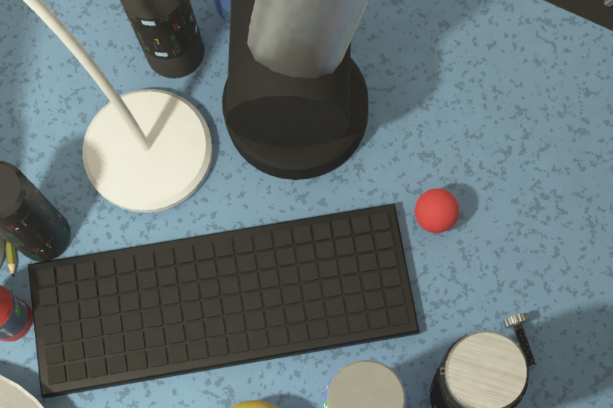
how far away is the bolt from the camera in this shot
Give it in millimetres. 892 millimetres
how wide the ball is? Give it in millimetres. 41 millimetres
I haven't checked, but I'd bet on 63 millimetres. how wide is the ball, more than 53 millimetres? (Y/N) N
